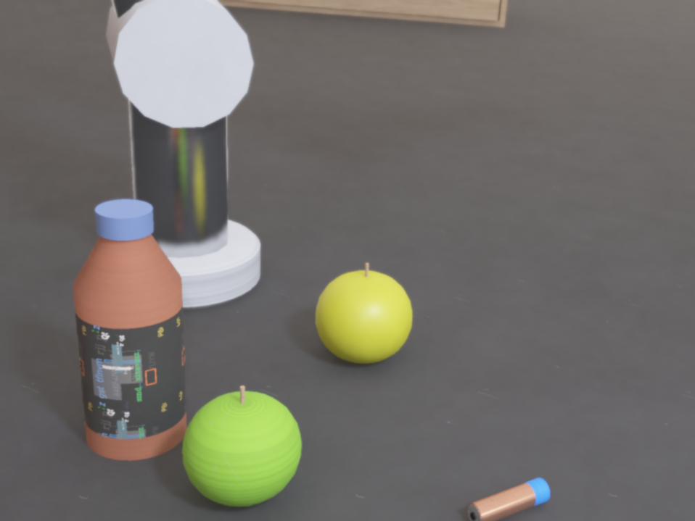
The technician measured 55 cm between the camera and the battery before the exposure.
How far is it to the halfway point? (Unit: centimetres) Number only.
27.5
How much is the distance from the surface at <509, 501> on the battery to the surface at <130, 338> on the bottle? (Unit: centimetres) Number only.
24.9
